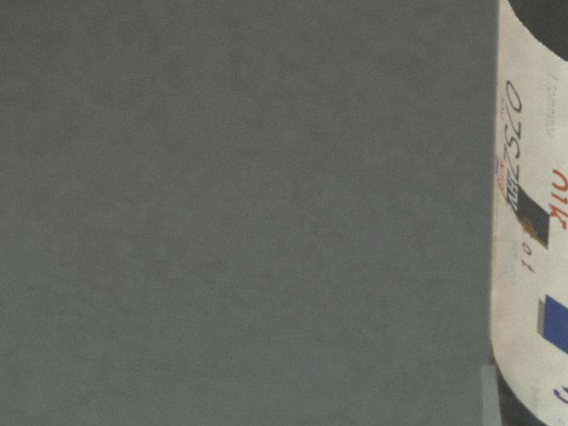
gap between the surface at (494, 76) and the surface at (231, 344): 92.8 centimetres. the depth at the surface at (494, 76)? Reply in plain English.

The depth is 307 centimetres.

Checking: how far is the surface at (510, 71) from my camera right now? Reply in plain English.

That's 49.9 centimetres.

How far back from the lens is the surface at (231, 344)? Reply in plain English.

237.7 centimetres.

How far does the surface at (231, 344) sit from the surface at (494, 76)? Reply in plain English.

It comes to 92.8 centimetres.

